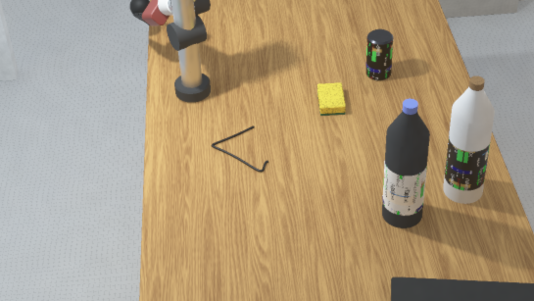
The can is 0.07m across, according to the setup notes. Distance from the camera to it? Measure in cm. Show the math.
Actual span = 7.0 cm (your figure)
Opposite edges: (366, 54), (390, 55)
Span in the image = sqrt((390 - 366)**2 + (55 - 54)**2) = 24 px
Focal length ~ 930 px
Distance = focal length * actual span / span in the image = 930 * 7.0 / 24 = 271.2 cm
